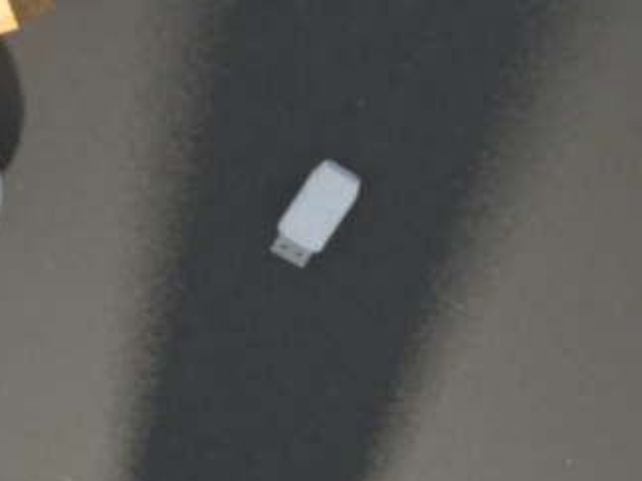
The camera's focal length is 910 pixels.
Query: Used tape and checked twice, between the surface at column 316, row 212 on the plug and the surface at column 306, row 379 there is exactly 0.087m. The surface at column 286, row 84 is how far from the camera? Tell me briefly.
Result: Depth: 0.359m.
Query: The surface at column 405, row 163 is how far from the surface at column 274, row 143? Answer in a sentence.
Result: I get 0.054m.
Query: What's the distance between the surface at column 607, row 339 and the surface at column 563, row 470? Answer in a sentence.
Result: It comes to 0.071m.
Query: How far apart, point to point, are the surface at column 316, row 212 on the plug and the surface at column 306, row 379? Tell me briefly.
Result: According to the information above, 0.087m.
